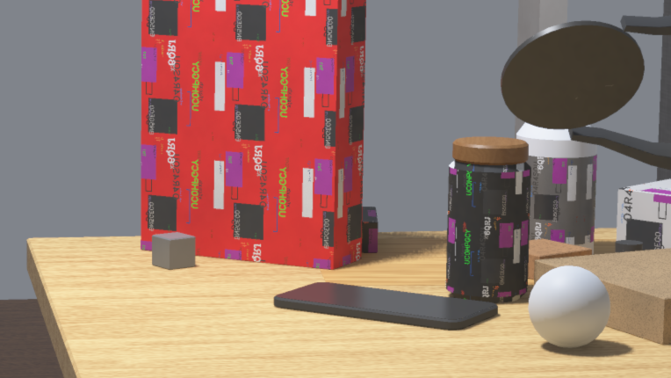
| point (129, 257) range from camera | 1.86 metres |
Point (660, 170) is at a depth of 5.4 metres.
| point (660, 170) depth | 5.4 metres |
